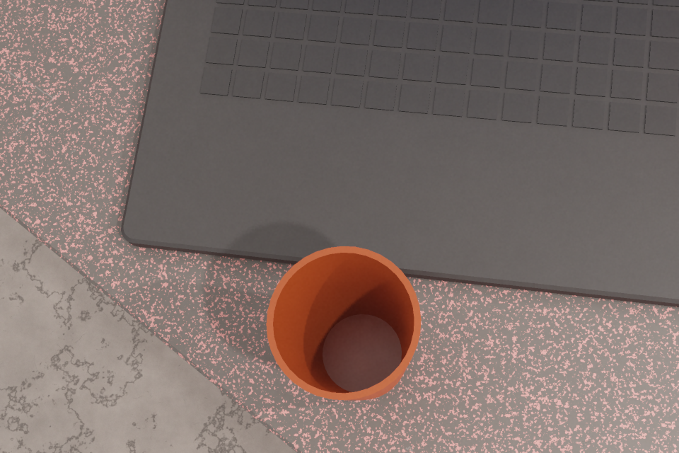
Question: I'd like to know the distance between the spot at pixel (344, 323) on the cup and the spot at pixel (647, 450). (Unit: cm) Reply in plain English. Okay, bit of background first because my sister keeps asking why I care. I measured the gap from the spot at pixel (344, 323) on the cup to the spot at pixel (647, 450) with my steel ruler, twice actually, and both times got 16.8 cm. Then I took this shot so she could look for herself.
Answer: 16.8 cm

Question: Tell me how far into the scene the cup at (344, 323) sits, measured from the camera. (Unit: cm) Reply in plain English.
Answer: 55.8 cm from the camera.

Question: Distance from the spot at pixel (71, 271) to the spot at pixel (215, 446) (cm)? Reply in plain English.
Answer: Straight line: 29.6 cm.

